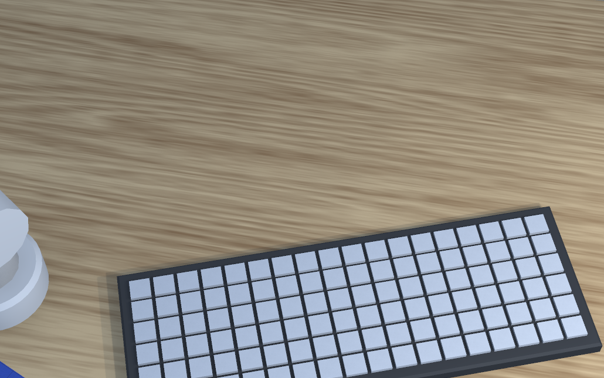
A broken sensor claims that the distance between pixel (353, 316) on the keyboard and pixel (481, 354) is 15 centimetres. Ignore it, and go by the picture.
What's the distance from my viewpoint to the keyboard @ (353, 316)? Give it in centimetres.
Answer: 86
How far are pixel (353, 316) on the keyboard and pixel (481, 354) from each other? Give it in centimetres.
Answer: 10.1
